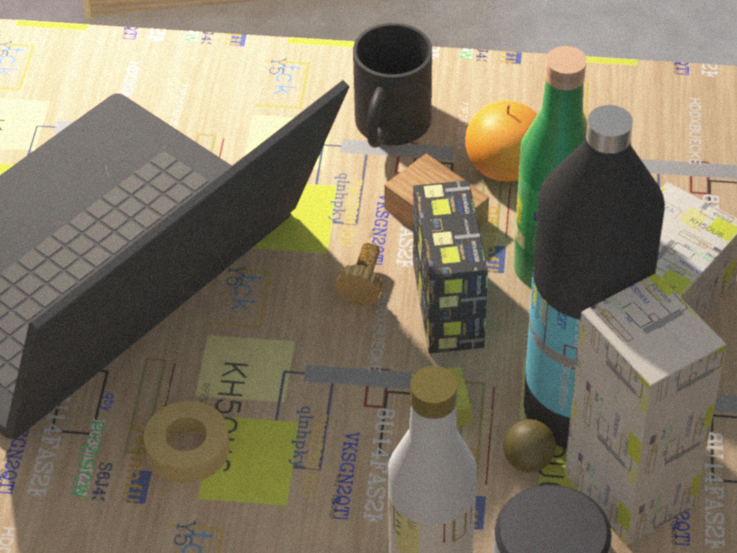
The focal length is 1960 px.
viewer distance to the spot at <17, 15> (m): 3.23
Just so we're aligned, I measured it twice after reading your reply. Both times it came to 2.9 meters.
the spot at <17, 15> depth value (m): 2.9
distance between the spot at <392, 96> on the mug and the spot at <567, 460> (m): 0.34
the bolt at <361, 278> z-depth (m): 1.41
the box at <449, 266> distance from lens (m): 1.35
